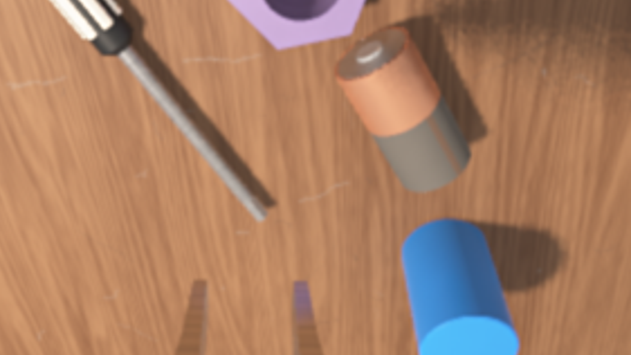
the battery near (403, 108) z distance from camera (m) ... 0.23
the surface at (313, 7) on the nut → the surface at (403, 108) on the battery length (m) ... 0.04
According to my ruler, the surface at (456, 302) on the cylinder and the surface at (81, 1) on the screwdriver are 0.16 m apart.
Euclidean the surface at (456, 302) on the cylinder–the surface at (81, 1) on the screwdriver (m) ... 0.16
